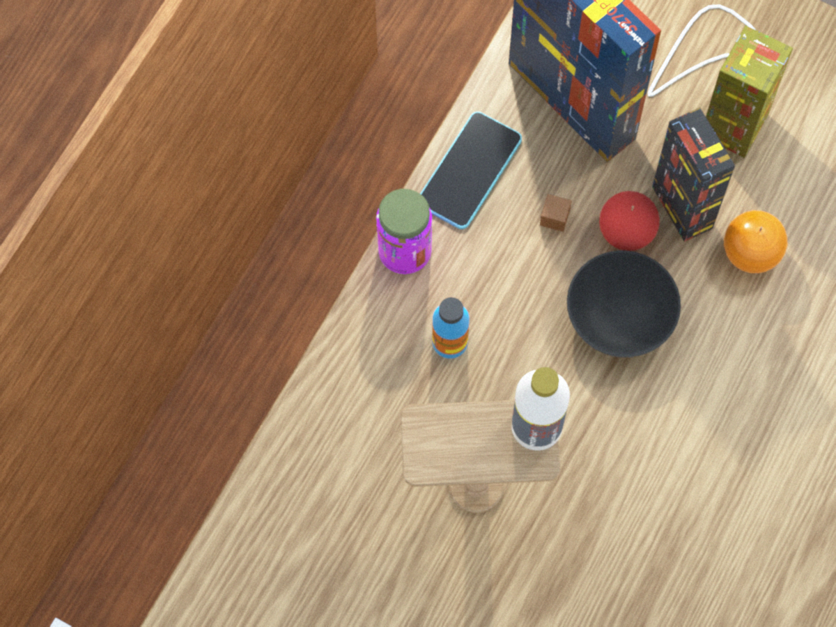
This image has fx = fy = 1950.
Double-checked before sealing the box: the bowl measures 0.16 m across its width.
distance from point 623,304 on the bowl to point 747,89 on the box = 0.35 m
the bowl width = 0.16 m
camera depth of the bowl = 2.83 m
